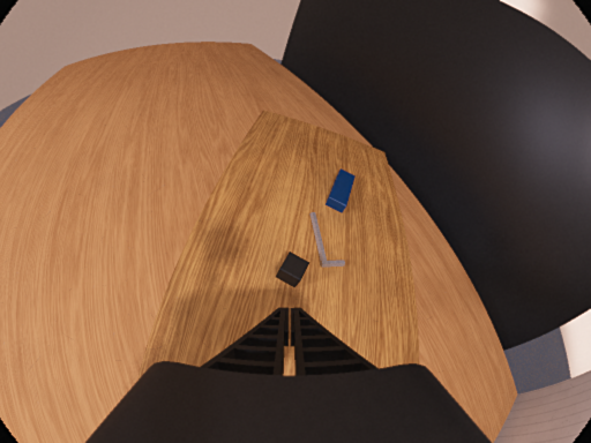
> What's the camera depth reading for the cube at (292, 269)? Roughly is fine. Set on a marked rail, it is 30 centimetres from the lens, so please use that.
30 centimetres.
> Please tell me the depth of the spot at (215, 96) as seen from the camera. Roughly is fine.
Roughly 62 centimetres.
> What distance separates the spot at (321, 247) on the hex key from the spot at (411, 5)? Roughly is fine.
Roughly 116 centimetres.
